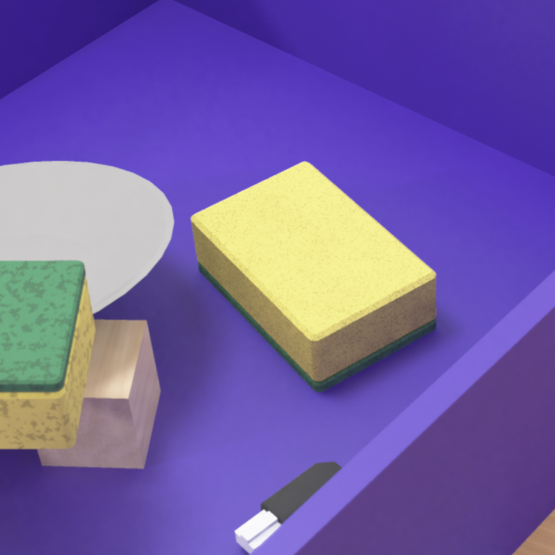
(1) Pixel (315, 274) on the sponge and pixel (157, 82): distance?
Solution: 0.218m.
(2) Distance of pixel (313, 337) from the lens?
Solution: 0.599m.
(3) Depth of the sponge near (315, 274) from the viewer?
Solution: 0.624m.
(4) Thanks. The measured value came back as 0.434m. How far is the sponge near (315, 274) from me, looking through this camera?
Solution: 0.434m.
